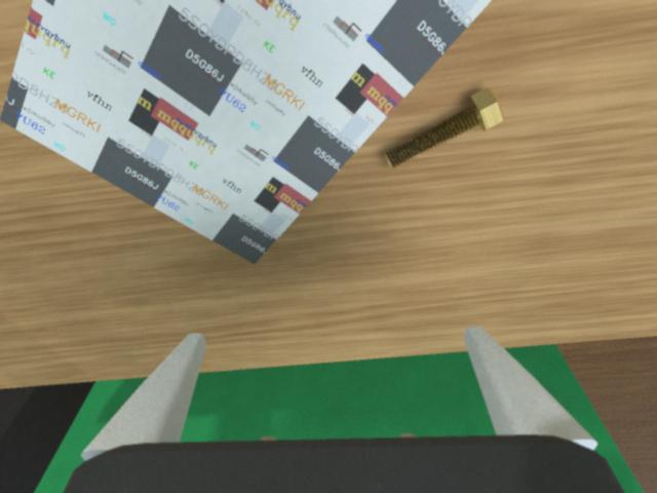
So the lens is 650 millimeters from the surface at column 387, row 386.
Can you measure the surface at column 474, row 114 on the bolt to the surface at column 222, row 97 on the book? 126 millimeters
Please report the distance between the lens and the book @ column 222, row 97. 171 millimeters
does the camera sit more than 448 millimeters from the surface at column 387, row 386 yes
